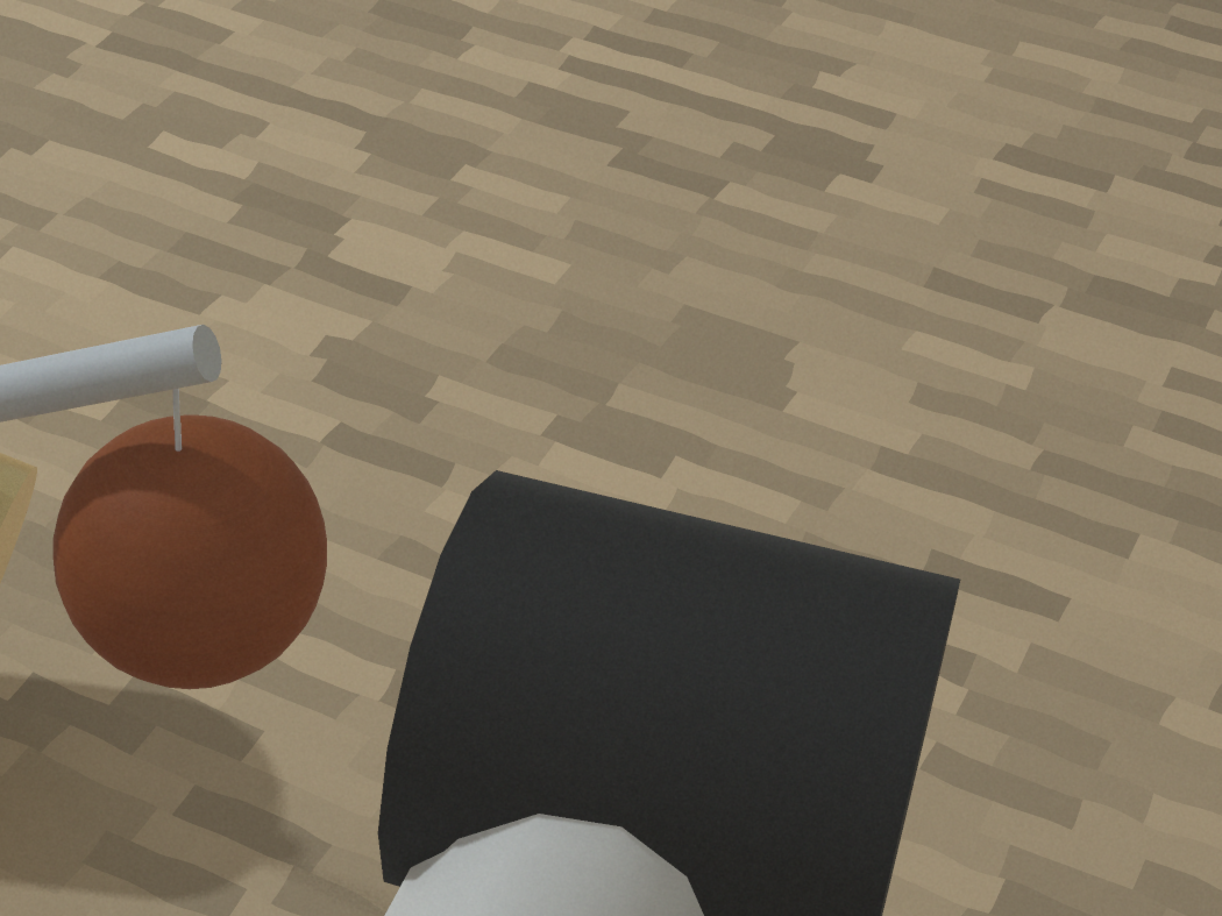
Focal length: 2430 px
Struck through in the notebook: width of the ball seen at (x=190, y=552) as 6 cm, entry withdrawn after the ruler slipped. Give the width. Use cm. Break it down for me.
Depth ≈ 57.8 cm
Opposite edges: (54, 551), (326, 551)
Size in the image = 326 - 54 = 272 px
Physical size = depth * size in the image / focal length = 57.8 * 272 / 2430 = 6.5 cm
